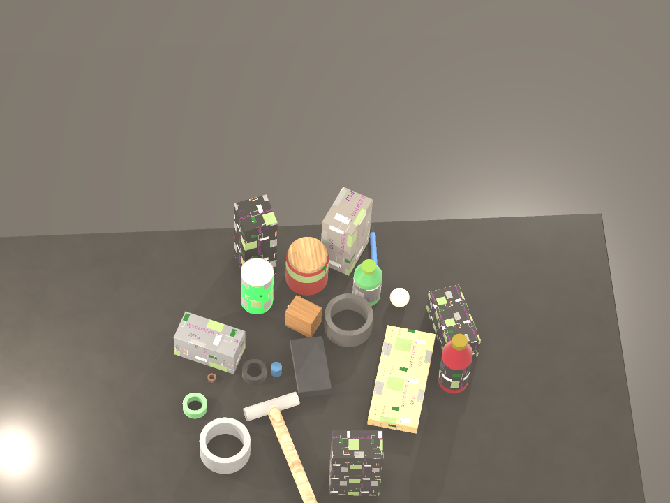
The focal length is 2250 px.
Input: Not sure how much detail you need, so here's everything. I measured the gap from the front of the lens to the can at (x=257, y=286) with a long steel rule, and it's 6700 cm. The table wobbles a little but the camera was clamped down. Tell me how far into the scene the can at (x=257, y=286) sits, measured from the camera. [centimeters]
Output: 6700 cm can't be right. It looks like about 449 cm.
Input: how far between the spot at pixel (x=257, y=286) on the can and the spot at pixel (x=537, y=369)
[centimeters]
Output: I'd say 59 cm.
